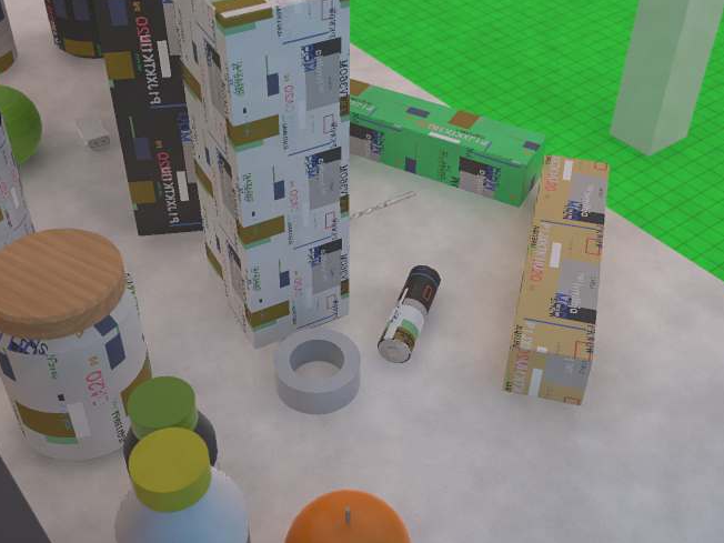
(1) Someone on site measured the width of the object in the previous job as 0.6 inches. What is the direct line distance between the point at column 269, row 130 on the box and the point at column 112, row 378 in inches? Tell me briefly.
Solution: ~5.9 inches
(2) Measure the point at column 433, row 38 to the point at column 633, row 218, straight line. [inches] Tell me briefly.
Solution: 35.5 inches or so.
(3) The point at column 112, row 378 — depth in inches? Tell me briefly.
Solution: Estimated at 18.4 inches.
